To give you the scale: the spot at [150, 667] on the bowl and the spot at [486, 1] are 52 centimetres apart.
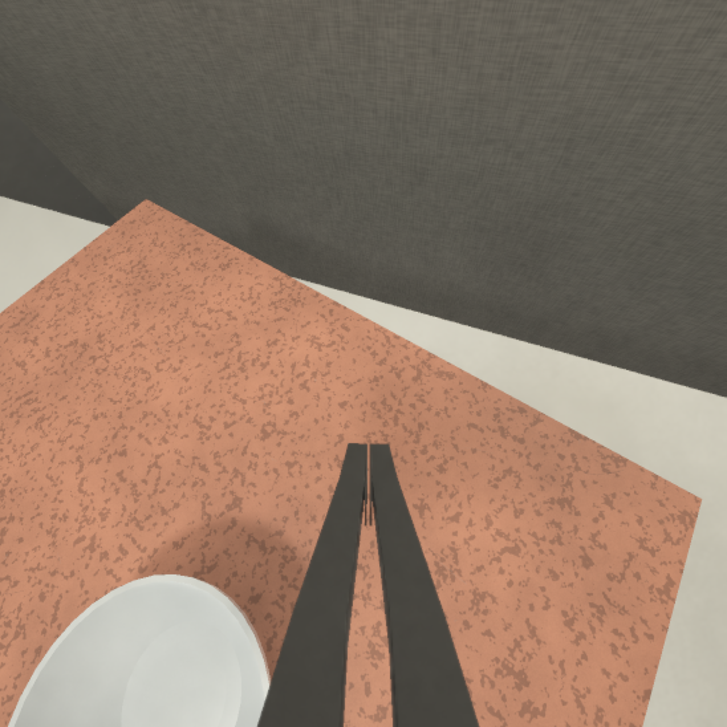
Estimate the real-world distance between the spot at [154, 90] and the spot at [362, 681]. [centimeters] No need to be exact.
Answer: Straight line: 69 centimetres.
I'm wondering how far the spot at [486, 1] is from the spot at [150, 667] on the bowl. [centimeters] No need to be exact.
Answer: Straight line: 52 centimetres.
